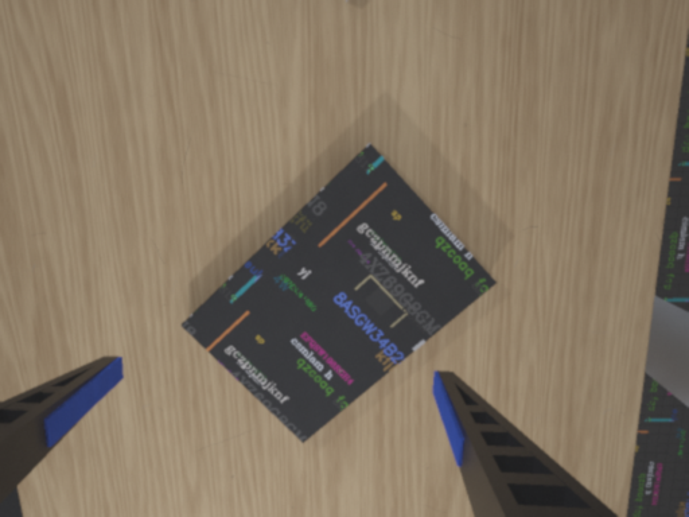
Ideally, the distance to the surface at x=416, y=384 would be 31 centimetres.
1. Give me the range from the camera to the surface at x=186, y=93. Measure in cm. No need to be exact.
36 centimetres
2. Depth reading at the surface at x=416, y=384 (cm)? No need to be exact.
40 centimetres
